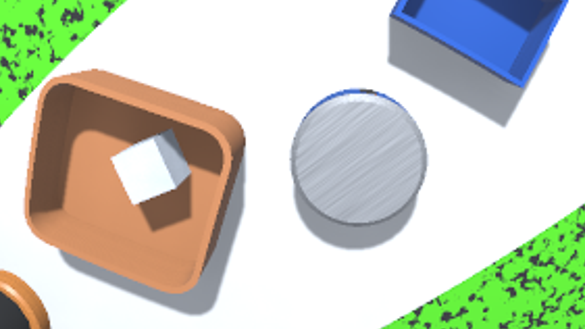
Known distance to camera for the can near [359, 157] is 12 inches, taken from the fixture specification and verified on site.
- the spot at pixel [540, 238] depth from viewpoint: 13.6 inches
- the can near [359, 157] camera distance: 12 inches
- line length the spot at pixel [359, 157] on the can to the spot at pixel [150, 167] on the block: 5.4 inches
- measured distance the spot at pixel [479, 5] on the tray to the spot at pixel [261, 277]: 10.1 inches
